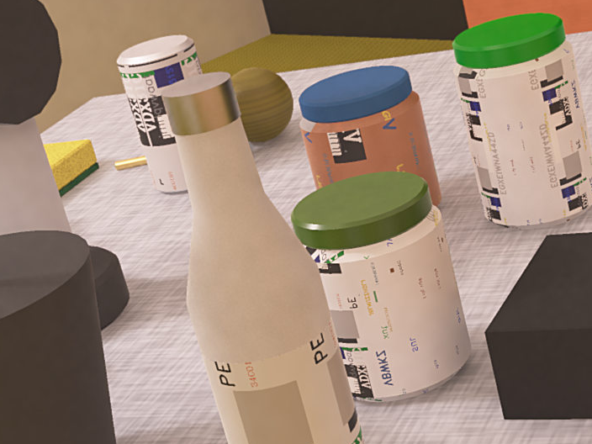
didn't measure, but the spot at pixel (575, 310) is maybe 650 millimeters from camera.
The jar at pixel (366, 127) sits 1028 millimeters from the camera.
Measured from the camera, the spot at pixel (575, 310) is 750 millimeters away.
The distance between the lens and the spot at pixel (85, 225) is 1253 millimeters.
